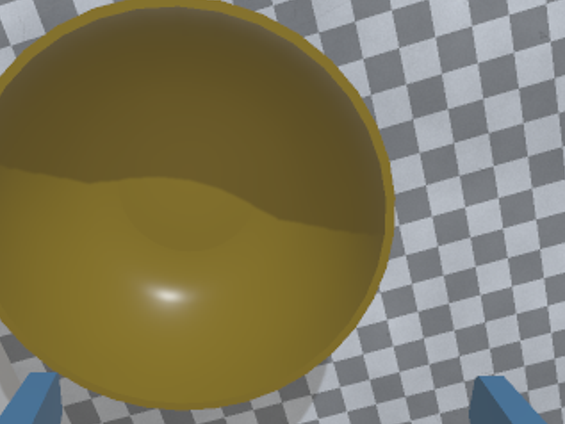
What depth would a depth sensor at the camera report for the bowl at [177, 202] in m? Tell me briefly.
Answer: In camera coordinates, the bowl at [177, 202] has a depth of 0.265 m.
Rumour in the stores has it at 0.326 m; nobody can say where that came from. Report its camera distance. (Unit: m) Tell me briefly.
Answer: Along the camera's viewing axis, the bowl at [177, 202] is 0.265 m out.
